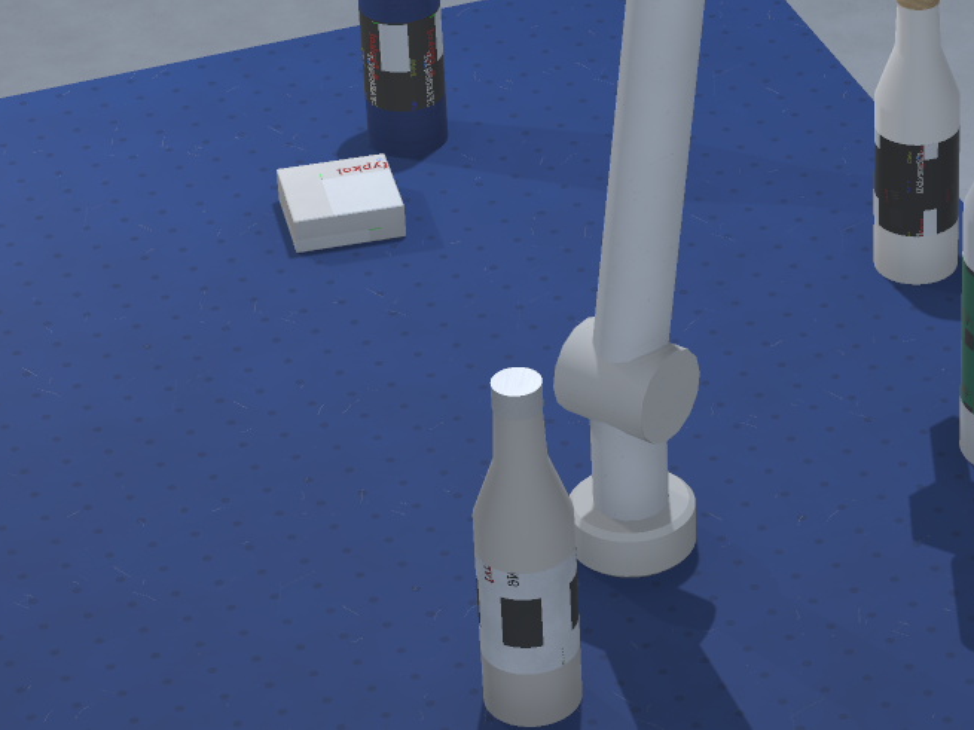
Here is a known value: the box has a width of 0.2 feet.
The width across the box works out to 0.2 feet.
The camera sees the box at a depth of 6.7 feet.
